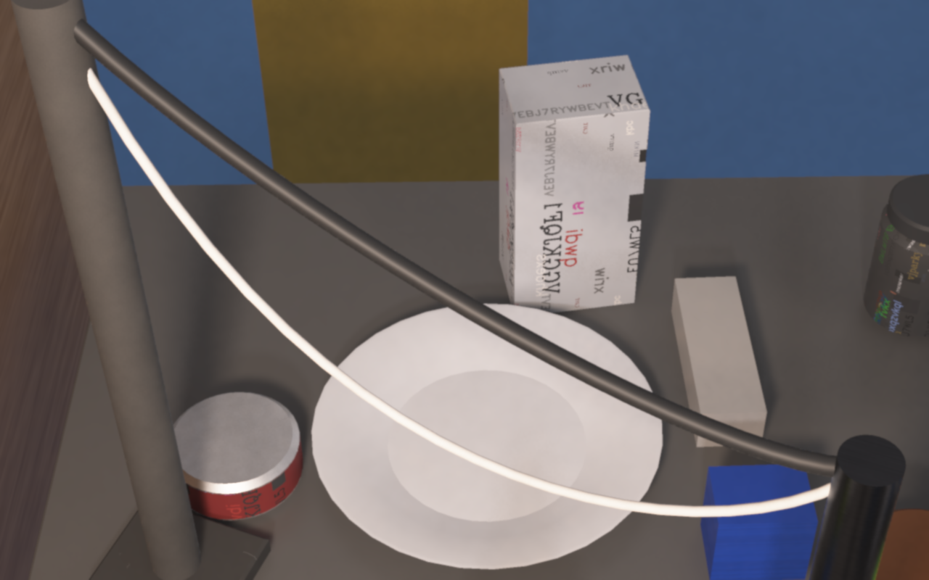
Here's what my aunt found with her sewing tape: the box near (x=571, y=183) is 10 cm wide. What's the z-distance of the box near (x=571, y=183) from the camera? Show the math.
True size ≈ 10.0 cm (your figure)
Edge pixels: (499, 184), (643, 184)
Size in pixels = 643 - 499 = 144 px
Focal length ≈ 1610 px
Depth = focal length * true size / size in pixels = 1610 * 10.0 / 144 = 111.8 cm
